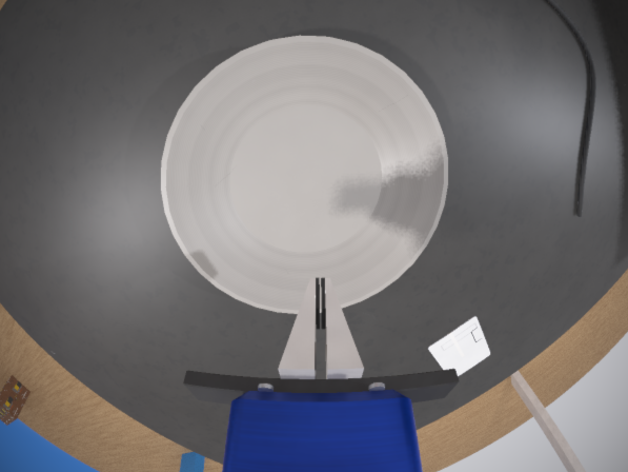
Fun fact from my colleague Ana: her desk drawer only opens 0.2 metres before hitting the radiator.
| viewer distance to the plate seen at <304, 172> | 0.158 metres |
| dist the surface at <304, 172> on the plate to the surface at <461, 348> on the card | 0.232 metres |
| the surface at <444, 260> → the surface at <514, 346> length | 0.196 metres |
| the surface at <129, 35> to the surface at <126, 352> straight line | 0.244 metres |
